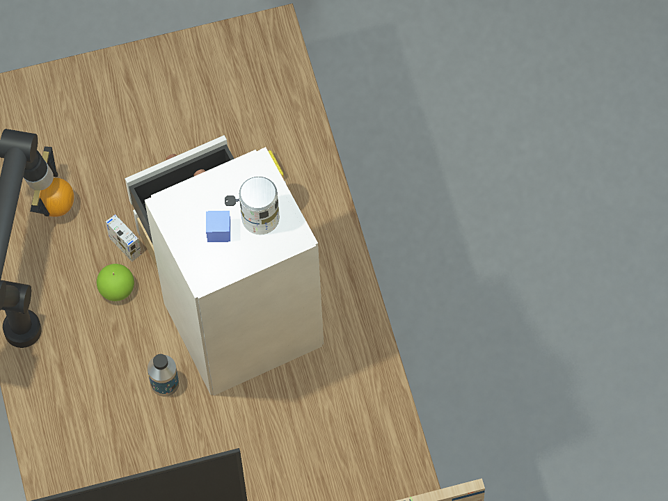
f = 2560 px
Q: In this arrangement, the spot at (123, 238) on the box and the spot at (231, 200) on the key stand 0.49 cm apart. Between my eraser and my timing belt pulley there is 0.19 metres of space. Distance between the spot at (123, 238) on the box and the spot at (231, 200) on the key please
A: It looks closer to 0.49 metres, so I'd double-check that 0.49 cm.
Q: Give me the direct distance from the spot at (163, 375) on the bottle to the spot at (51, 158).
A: roughly 0.53 metres
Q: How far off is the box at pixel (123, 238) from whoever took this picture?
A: roughly 5.41 metres
